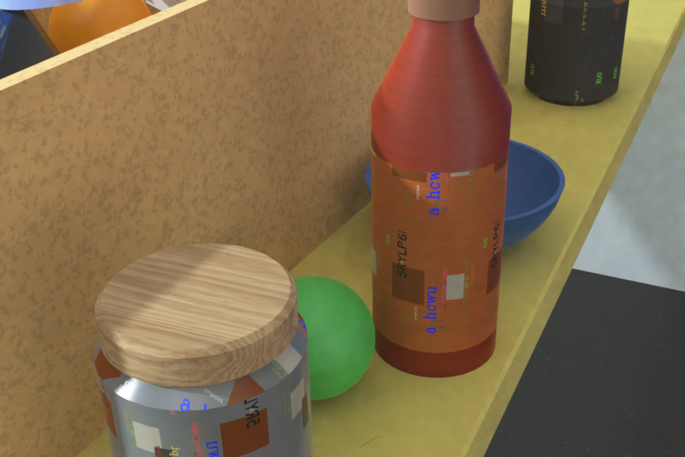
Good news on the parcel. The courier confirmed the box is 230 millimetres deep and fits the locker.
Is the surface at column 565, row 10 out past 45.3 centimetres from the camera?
Yes

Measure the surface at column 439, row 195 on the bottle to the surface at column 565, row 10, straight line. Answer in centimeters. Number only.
34.8

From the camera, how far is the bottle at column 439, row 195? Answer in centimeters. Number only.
41.6

